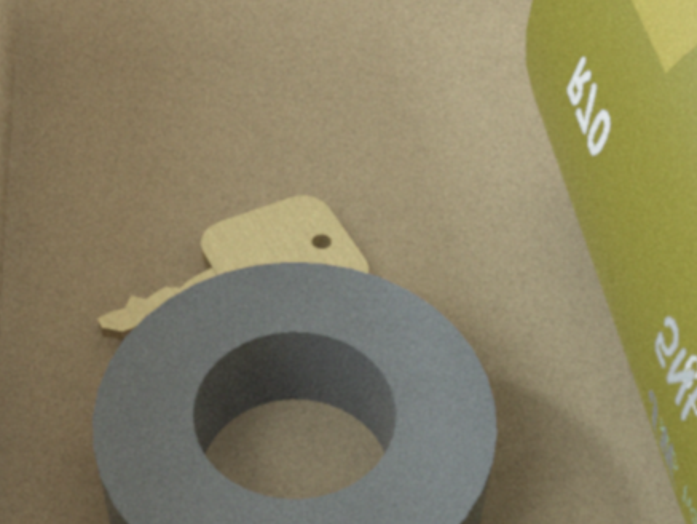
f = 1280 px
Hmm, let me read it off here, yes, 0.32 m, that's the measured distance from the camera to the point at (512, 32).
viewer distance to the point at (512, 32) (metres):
0.32
